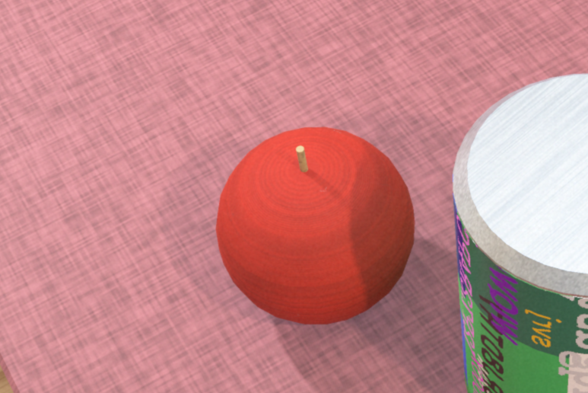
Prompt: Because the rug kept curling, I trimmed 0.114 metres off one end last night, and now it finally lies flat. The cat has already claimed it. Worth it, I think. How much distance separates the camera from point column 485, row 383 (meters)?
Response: 0.408

